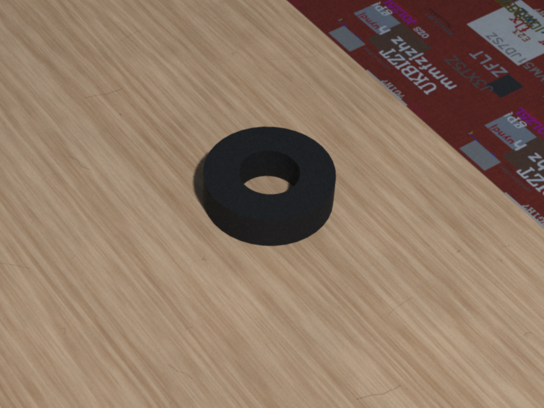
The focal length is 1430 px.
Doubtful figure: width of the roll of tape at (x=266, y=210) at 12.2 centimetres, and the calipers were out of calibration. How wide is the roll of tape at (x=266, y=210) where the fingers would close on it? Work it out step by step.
Distance ≈ 73.8 cm
Edges: (203, 186), (334, 186)
Span in pixels = 334 - 203 = 131 px
True span = distance * span in pixels / focal length = 73.8 * 131 / 1430 = 6.8 cm
